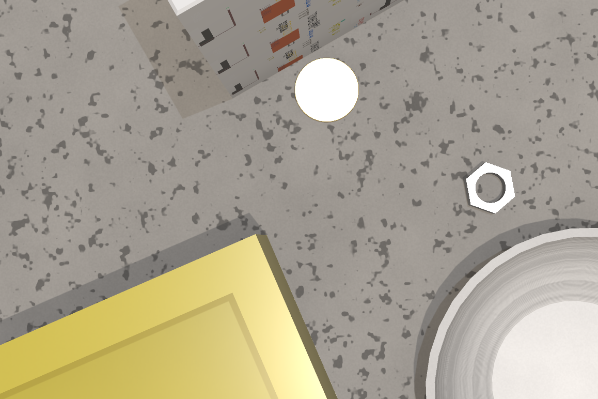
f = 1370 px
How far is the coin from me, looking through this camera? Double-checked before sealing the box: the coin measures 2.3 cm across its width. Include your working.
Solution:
Actual size ≈ 2.3 cm (from the question)
Edge pixels: (294, 89), (358, 89)
Size in the image = 358 - 294 = 64 px
Depth = focal length * actual size / size in the image = 1370 * 2.3 / 64 = 49.2 cm
